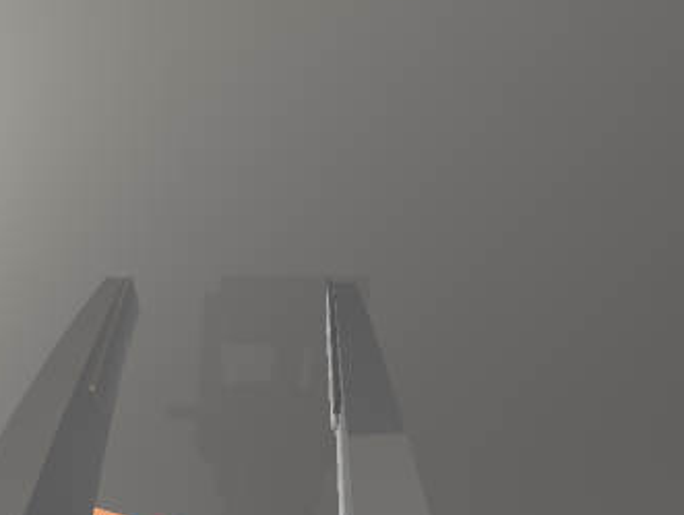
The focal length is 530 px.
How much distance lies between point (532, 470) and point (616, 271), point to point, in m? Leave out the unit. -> 0.241
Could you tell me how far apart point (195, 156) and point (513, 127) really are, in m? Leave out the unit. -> 0.14
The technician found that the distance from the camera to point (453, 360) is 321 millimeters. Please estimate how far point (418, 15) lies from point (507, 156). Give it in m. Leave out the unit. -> 0.078
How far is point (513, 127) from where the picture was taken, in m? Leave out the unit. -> 0.22
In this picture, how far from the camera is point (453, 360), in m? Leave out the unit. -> 0.321
